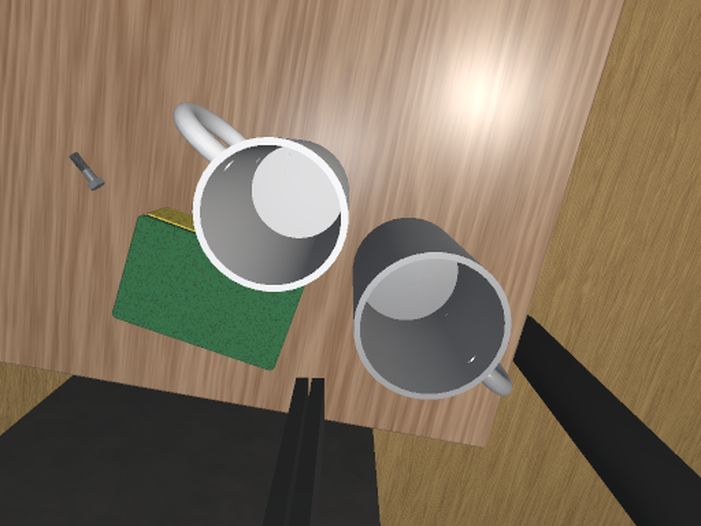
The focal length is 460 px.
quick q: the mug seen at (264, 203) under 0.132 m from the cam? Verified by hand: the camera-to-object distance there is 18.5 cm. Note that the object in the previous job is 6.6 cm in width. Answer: no
